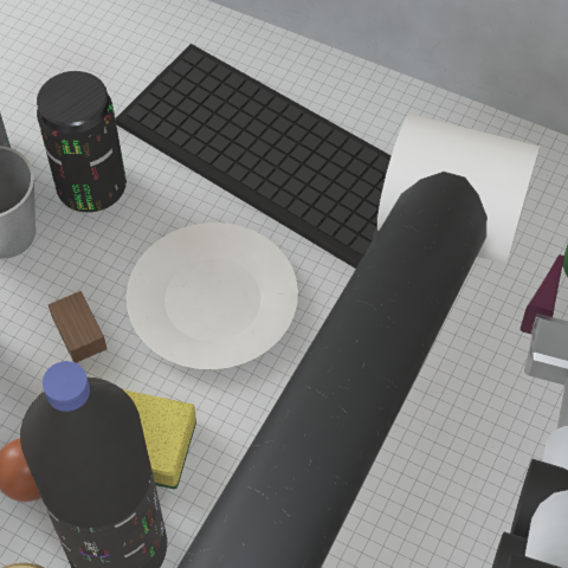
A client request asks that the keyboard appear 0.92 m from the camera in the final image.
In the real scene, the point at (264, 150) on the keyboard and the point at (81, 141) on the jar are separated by 0.21 m, point to point.
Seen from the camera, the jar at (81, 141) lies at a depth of 1.22 m.
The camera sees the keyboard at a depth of 1.34 m.
